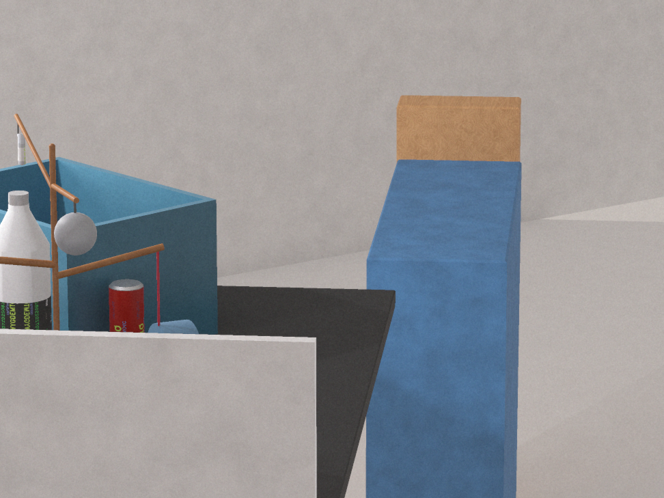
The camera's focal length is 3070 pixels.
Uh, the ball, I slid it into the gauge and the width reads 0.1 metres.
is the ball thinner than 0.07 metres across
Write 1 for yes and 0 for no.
0

